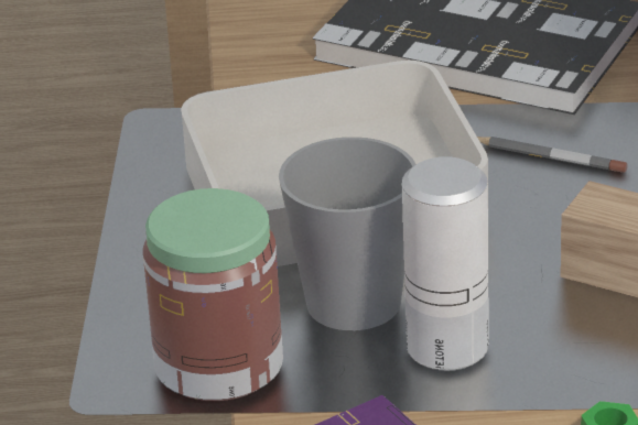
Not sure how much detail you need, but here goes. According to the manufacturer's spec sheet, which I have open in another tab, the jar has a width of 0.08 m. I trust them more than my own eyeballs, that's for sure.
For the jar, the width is 0.08 m.
